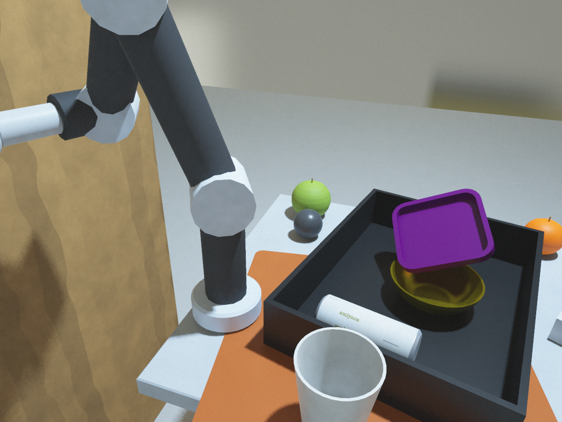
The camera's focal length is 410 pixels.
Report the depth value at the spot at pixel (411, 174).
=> The spot at pixel (411, 174) has a depth from the camera of 301.6 centimeters.
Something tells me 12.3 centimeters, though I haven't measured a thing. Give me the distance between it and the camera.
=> The camera sees the spot at pixel (411, 174) at a depth of 301.6 centimeters.
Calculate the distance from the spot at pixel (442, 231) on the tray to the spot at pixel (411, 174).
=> Straight-line distance, the spot at pixel (442, 231) on the tray to the spot at pixel (411, 174): 248.2 centimeters.
